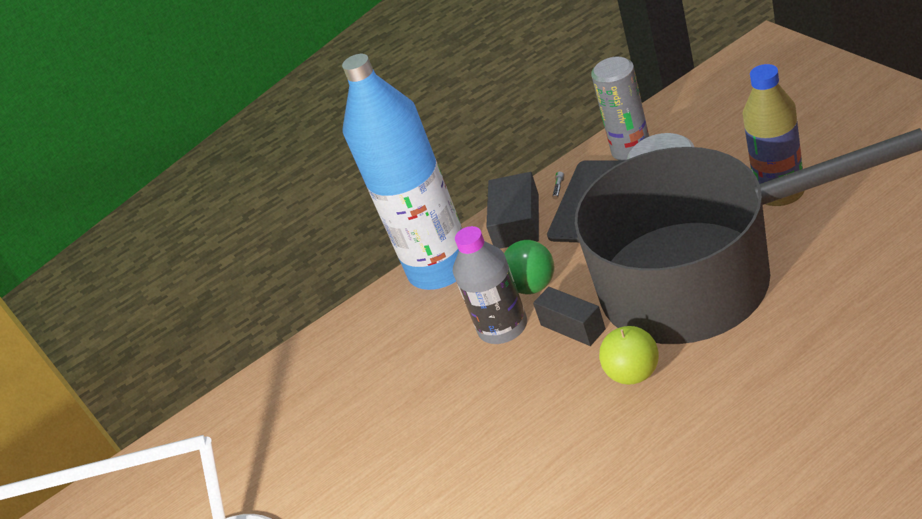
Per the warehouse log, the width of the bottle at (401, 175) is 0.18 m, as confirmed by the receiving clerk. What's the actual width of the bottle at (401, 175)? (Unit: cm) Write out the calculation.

Actual size = 18.0 cm (from the question)
Answer: 18.0 cm
